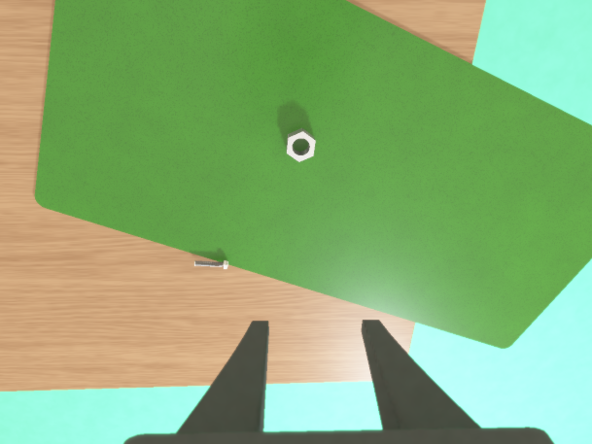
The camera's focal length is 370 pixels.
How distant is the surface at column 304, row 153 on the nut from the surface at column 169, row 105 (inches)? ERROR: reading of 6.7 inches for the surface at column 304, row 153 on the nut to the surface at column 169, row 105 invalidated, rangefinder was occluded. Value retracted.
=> around 5.2 inches
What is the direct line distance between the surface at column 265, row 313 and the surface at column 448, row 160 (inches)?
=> around 10.8 inches
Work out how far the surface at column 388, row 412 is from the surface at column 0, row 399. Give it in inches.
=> around 75.2 inches
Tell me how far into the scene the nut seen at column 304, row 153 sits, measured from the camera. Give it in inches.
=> around 13.9 inches
